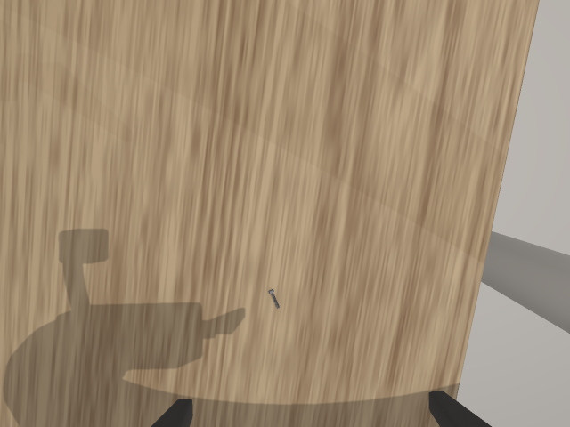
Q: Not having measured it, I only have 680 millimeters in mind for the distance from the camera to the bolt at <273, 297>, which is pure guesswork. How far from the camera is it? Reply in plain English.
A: About 354 millimeters from the camera.
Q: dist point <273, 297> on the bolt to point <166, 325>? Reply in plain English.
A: Close to 110 millimeters.
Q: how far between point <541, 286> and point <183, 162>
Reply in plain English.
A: About 451 millimeters, straight-line.
